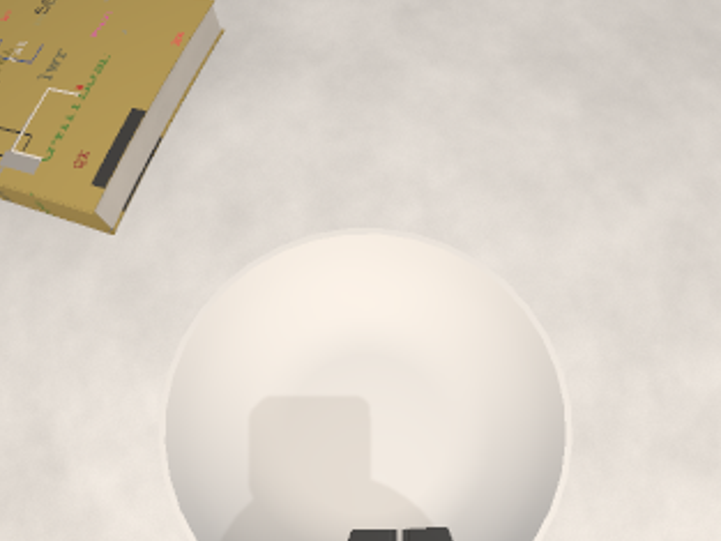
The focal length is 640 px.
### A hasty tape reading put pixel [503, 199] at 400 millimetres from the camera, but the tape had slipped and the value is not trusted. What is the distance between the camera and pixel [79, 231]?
Maybe 337 millimetres.

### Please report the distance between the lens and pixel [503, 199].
The camera is 331 millimetres from pixel [503, 199].

